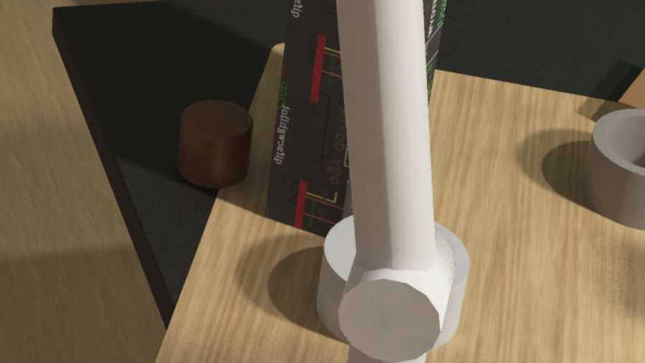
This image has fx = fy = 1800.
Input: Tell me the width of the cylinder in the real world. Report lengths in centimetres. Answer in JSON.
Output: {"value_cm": 5}
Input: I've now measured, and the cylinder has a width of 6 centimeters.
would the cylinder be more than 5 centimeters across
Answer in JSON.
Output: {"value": true}
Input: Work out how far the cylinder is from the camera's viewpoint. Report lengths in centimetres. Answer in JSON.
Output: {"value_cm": 151}
